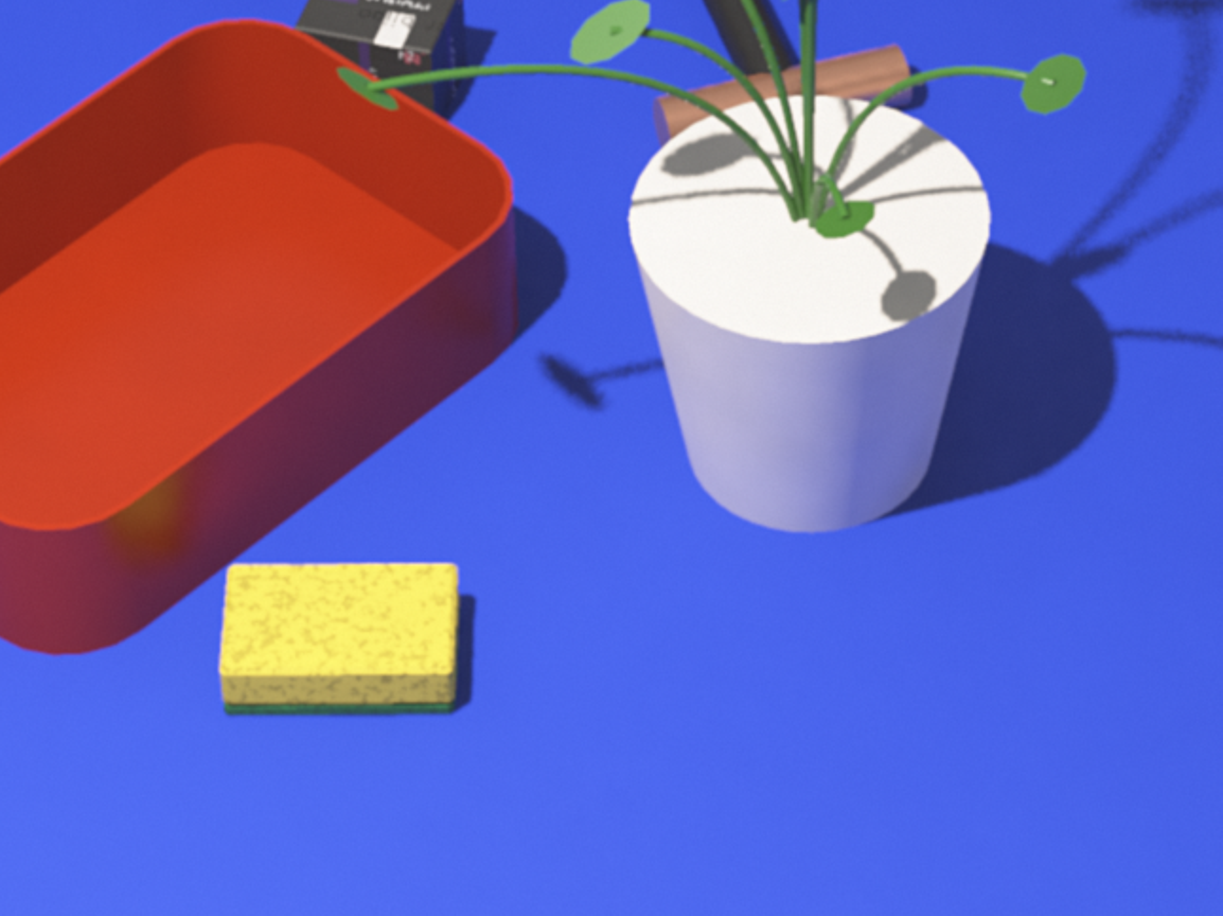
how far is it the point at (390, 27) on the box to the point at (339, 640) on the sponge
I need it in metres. 0.34 m
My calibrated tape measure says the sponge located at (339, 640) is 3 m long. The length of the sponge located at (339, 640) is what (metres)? 3 m can't be right. It looks like about 0.09 m.
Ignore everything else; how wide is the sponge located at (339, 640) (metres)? 0.06 m
